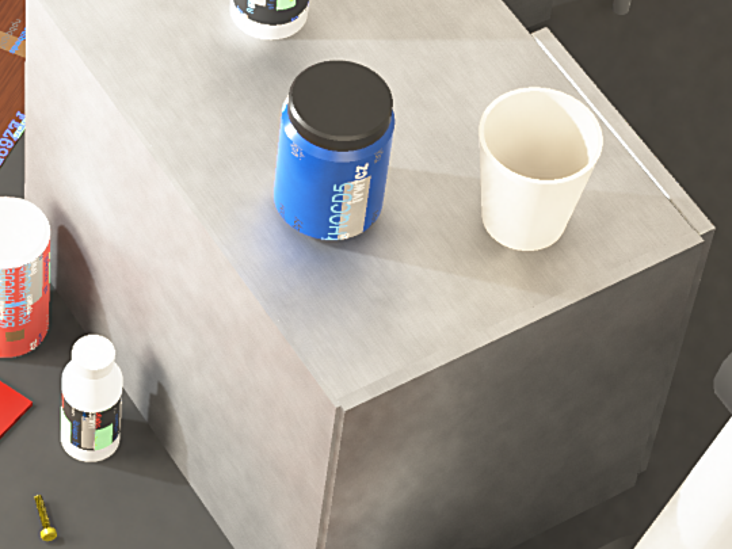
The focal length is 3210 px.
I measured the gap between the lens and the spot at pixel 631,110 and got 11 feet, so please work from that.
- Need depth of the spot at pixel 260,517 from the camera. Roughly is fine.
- It's 9 feet away.
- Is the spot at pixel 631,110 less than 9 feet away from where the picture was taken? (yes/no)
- no
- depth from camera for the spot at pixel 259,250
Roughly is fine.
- Depth: 9 feet.
